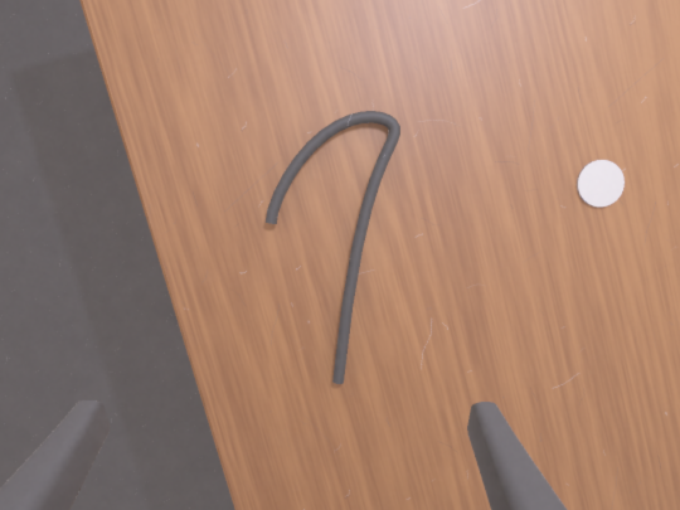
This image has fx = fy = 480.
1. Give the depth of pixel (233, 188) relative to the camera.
About 249 millimeters
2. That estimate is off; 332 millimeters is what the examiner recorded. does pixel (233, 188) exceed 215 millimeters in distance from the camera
Yes
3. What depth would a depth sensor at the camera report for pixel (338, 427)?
About 355 millimeters
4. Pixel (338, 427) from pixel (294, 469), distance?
About 45 millimeters
